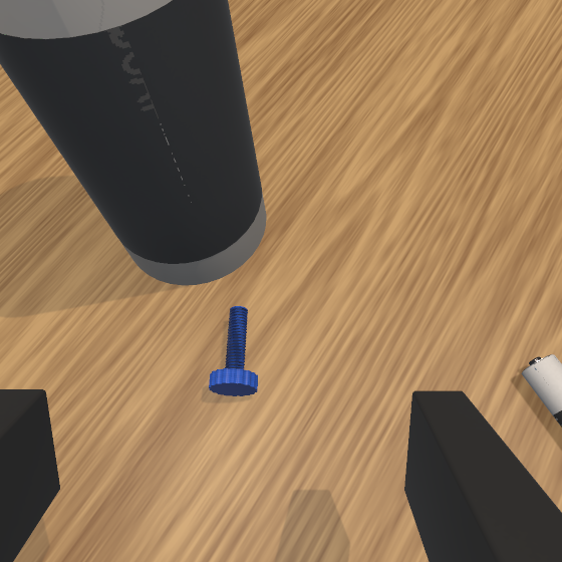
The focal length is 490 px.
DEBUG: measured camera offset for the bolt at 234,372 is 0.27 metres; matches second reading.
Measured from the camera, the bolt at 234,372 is 0.27 metres away.
